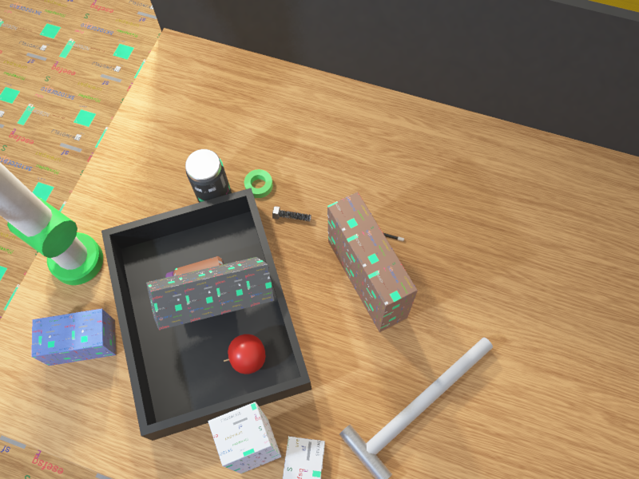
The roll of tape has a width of 5.7 centimetres.
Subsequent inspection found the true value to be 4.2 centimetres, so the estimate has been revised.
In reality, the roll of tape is 4.2 centimetres wide.
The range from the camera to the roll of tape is 99.4 centimetres.
